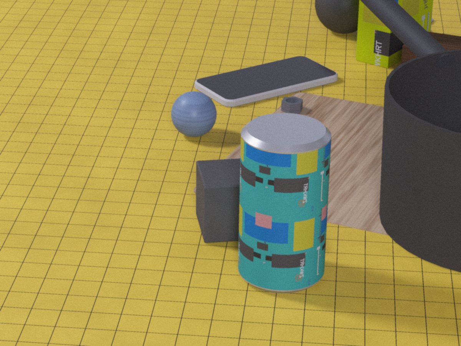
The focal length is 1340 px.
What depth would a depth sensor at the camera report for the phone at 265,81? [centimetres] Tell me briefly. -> 136 cm from the camera.
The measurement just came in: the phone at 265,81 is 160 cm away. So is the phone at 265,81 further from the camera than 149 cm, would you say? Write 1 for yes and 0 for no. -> 1
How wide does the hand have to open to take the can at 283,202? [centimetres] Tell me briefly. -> 8 cm
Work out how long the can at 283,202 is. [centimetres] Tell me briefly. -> It's 16 cm long.
